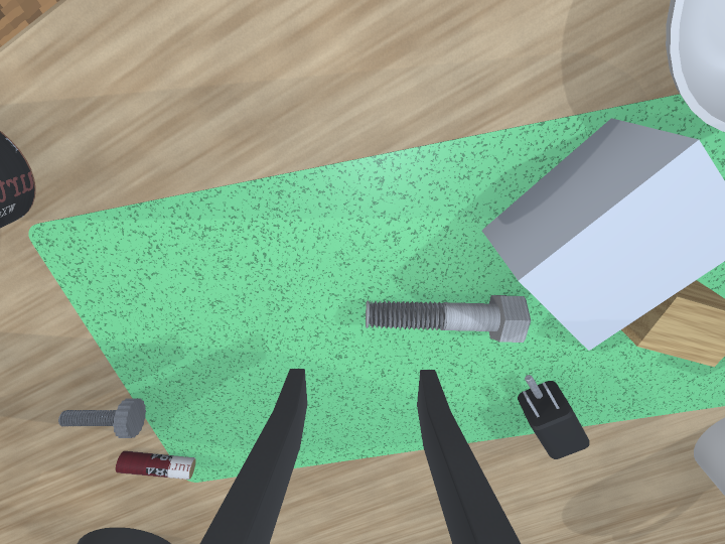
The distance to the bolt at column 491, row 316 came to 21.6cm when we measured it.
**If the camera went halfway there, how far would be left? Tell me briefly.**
That comes to 10.8cm.

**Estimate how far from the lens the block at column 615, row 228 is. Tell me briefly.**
The depth is 15.4cm.

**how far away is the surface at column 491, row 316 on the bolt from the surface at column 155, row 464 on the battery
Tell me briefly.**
It comes to 25cm.

